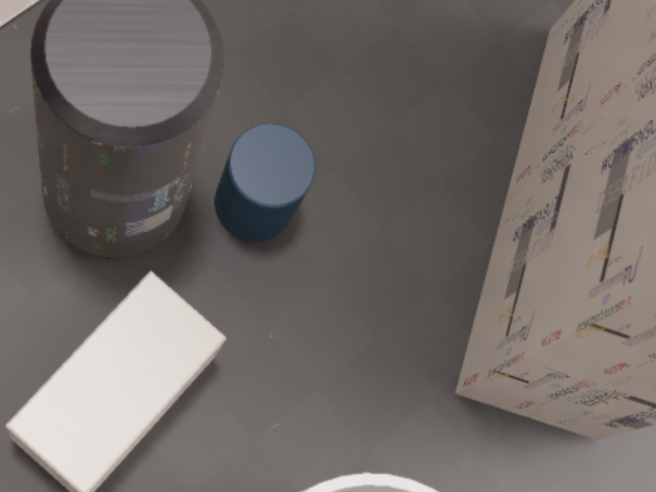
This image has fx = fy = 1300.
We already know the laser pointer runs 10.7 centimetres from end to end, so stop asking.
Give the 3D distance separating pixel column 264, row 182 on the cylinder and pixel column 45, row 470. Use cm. Close to 12.7 centimetres.
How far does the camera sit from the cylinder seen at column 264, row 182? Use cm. Close to 44.1 centimetres.
